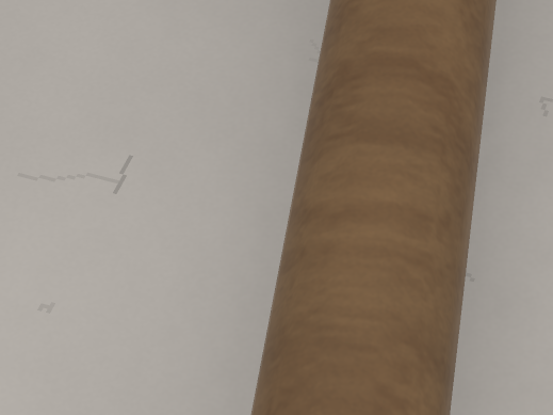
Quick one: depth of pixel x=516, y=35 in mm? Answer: 319 millimetres
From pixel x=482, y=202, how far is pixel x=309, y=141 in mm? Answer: 32 millimetres
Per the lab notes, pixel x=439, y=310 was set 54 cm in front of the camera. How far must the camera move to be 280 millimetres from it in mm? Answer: 260 millimetres
